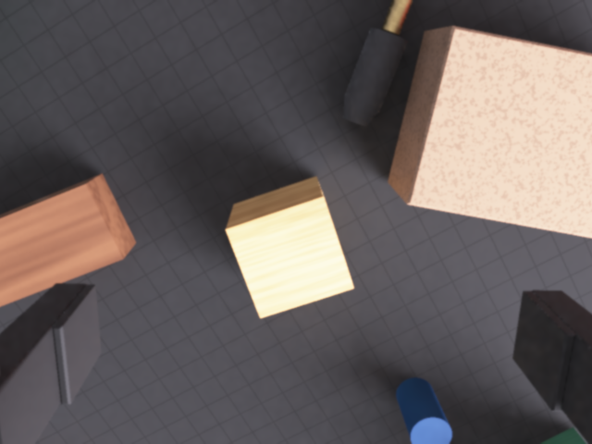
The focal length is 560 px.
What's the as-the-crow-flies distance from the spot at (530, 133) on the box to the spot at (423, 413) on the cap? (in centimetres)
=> 10.8
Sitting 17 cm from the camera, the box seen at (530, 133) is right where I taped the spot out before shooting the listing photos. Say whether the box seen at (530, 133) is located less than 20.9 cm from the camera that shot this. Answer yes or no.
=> yes
